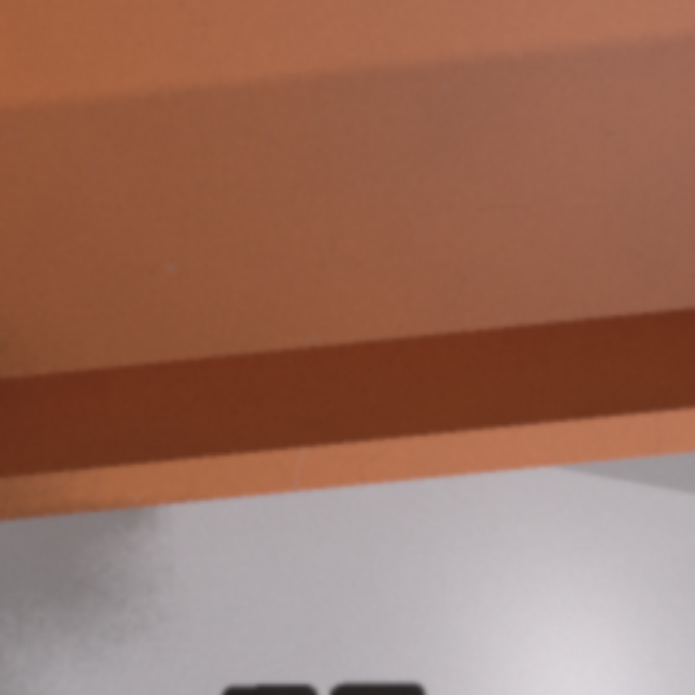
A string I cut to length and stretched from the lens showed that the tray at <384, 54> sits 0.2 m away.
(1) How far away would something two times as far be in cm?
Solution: 40 cm
